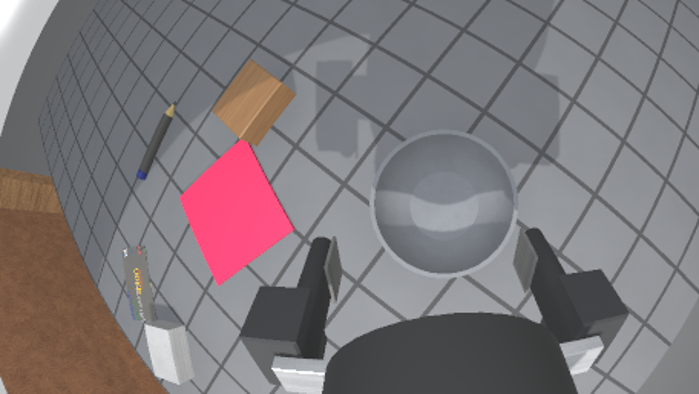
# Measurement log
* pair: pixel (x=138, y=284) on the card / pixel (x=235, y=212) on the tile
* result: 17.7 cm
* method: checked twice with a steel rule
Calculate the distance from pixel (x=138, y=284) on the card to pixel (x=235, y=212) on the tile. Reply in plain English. It comes to 17.7 cm.
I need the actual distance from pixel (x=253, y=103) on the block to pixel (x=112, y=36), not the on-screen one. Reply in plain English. It comes to 41.3 cm.
